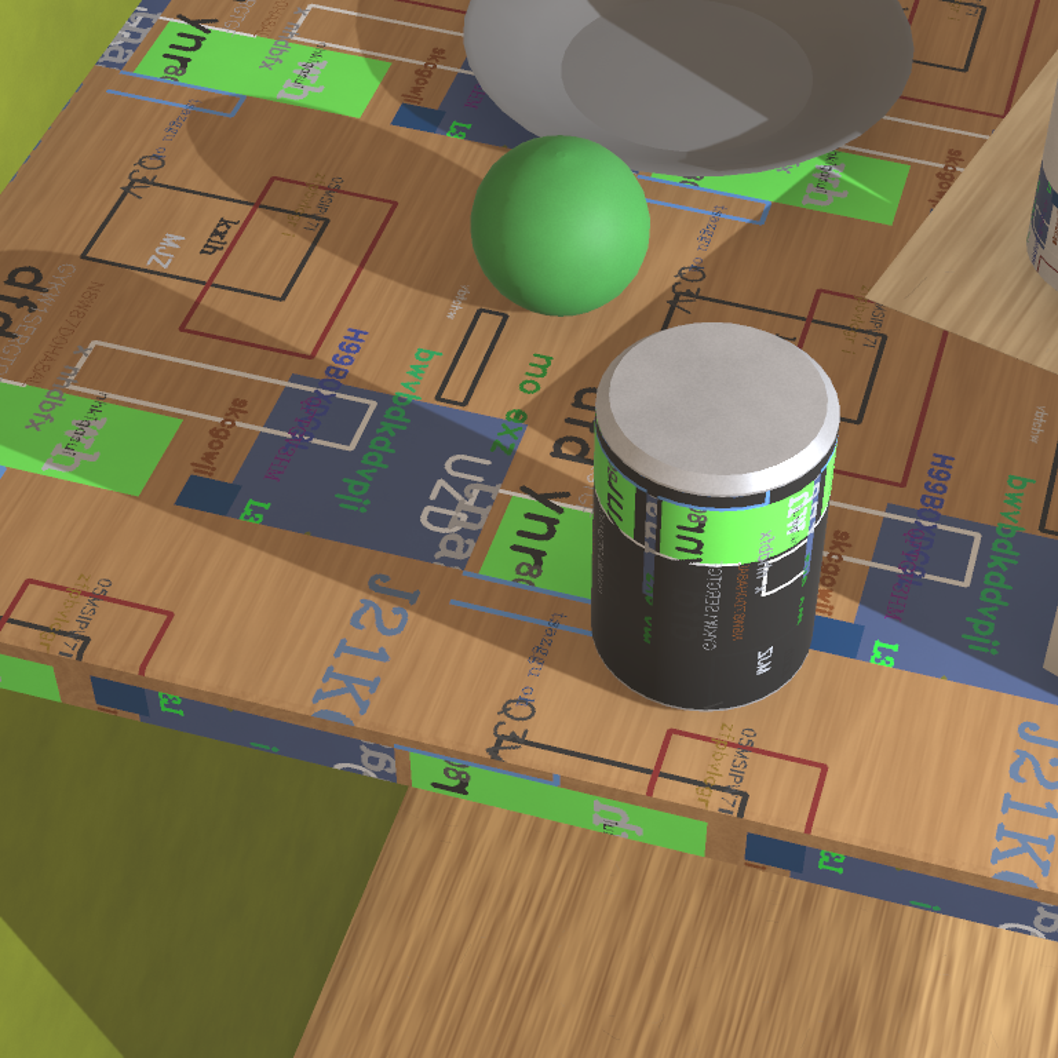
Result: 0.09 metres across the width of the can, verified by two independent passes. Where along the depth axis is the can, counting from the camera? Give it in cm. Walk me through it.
Actual size ≈ 9.0 cm (given)
Edges: (592, 512), (825, 521)
Size in the image = √((825 − 592)² + (521 − 512)²) = 233 px
Focal length ≈ 2370 px
Distance = focal length × actual size ÷ size in the image = 2370 × 9.0 ÷ 233 = 91.5 cm
